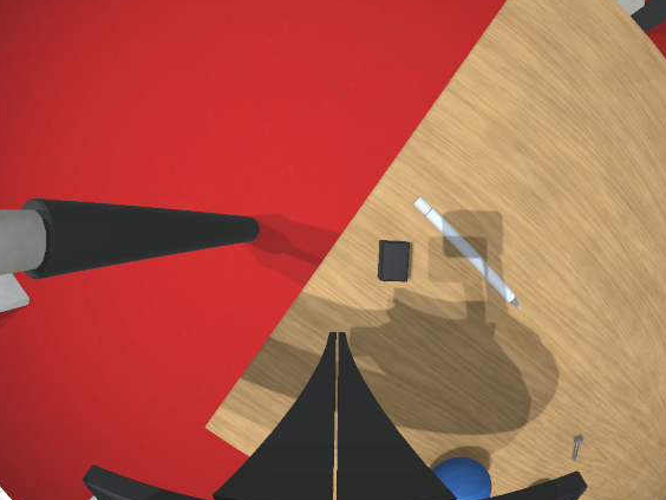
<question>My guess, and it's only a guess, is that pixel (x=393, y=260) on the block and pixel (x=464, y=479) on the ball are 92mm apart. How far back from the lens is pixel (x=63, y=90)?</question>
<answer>The z-distance from the camera to pixel (x=63, y=90) is 1073mm.</answer>
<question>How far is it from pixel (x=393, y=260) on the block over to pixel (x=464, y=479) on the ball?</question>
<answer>In the real scene, pixel (x=393, y=260) on the block and pixel (x=464, y=479) on the ball are separated by 202mm, point to point.</answer>
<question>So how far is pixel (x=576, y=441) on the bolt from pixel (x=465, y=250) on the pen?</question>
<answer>Measured in 3D, the distance from pixel (x=576, y=441) on the bolt to pixel (x=465, y=250) on the pen is 283mm.</answer>
